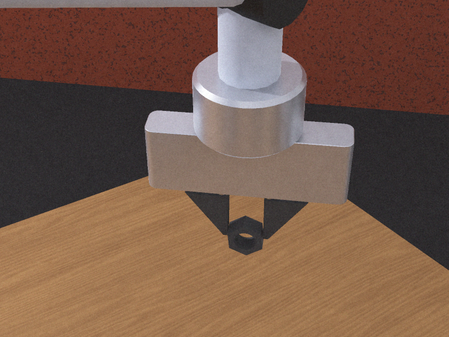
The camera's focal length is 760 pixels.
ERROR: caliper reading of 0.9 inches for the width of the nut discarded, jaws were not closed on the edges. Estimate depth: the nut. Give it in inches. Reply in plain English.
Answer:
Its depth is about 23.3 inches.
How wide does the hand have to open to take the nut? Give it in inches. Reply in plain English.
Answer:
About 1 inch across.
